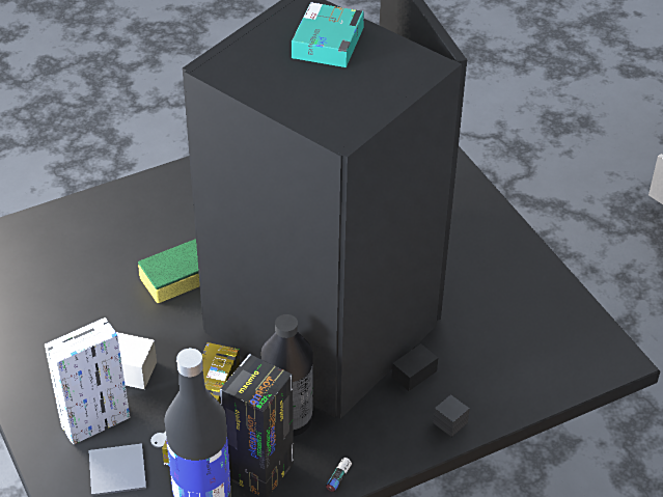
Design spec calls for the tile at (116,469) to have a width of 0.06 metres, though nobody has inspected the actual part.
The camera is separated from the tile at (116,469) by 1.87 metres.
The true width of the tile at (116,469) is 0.07 metres.
